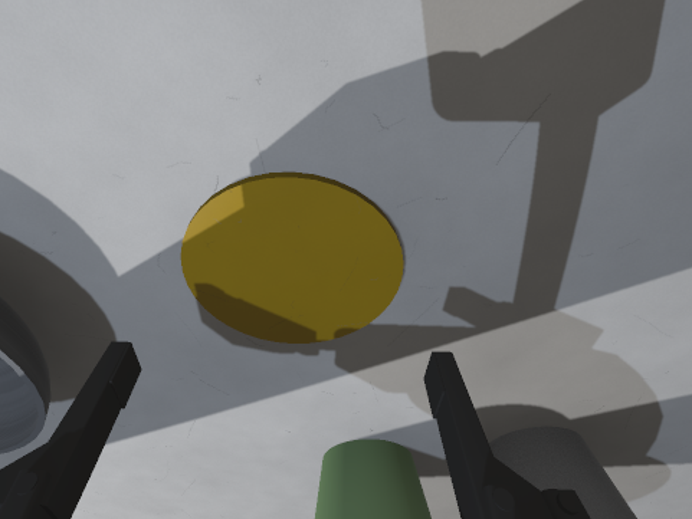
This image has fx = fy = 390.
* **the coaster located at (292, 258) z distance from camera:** 154 millimeters.
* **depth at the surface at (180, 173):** 131 millimeters.
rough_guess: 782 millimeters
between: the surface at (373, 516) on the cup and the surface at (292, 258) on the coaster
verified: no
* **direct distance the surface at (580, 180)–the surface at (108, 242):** 181 millimeters.
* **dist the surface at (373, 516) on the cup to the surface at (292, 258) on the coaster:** 163 millimeters.
